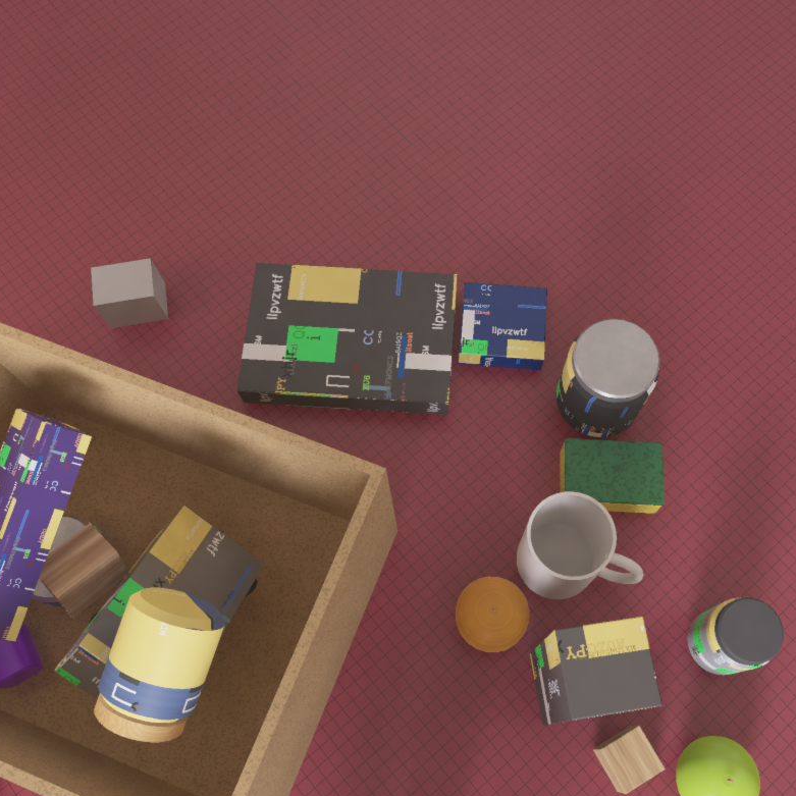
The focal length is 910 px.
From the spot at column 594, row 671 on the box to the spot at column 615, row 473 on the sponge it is 26.1 cm.
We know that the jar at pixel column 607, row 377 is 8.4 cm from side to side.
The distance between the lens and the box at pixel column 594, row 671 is 67.7 cm.
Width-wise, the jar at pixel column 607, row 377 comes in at 8.4 cm.
